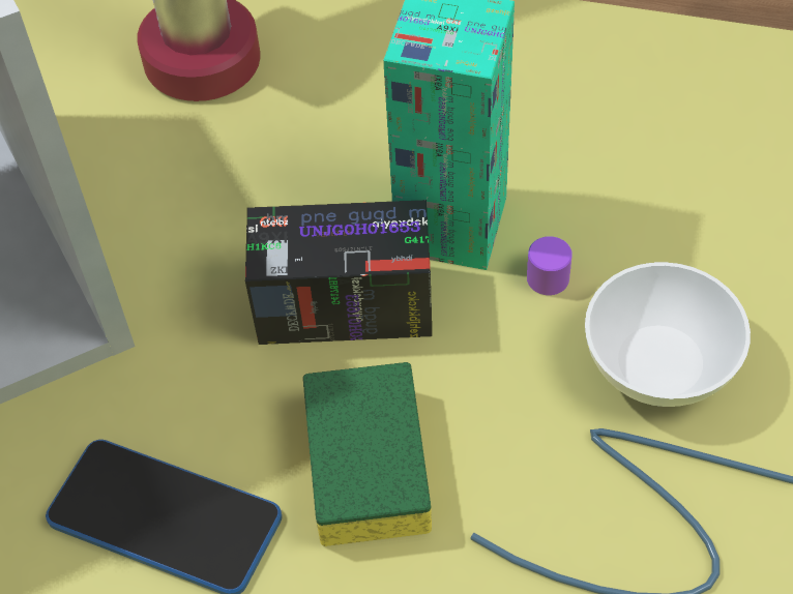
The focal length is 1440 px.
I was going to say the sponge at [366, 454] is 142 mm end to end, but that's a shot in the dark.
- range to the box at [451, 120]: 933 mm.
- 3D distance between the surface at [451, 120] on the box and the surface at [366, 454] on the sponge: 224 mm.
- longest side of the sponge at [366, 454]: 118 mm.
